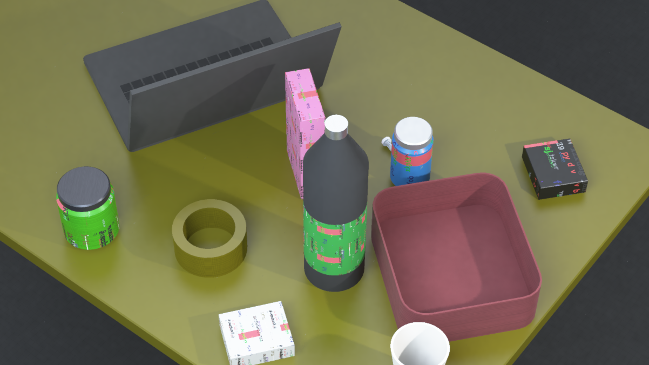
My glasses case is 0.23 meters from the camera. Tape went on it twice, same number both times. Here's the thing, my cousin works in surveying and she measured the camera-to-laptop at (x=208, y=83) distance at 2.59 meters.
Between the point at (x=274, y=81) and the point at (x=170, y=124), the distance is 0.21 meters.
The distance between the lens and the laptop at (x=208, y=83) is 2.59 meters.
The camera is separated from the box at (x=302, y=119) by 2.5 meters.
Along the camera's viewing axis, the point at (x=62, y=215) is 2.53 meters out.
